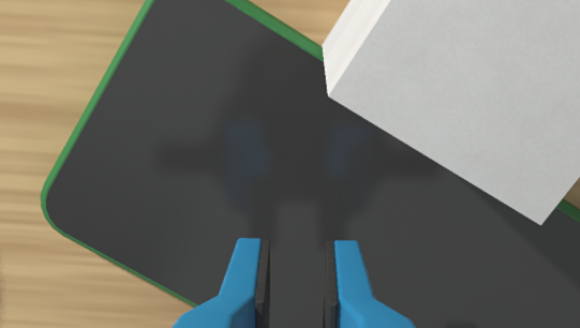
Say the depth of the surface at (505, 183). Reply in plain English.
I'd estimate 0.149 m.

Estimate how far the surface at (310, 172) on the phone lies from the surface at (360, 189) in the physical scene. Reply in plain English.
0.014 m or so.

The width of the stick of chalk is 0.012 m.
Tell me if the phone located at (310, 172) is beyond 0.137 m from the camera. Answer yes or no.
yes

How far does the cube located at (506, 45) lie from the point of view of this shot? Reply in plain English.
About 0.14 m.

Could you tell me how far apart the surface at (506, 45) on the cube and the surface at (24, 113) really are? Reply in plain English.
My estimate is 0.122 m.

